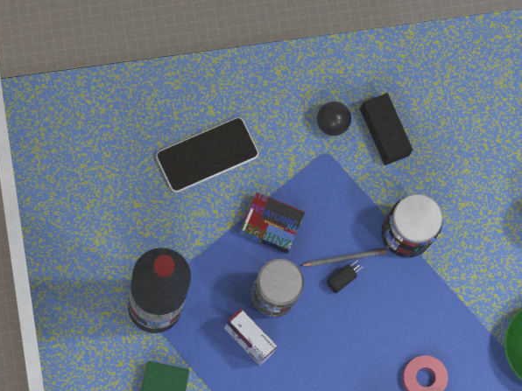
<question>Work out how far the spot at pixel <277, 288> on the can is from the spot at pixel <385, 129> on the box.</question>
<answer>Estimated: 0.35 m.</answer>
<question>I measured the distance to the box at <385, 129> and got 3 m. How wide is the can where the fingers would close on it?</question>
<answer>0.07 m</answer>
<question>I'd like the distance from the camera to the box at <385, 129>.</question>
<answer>It's 3 m.</answer>
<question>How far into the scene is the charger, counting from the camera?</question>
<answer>The camera is 2.96 m from the charger.</answer>
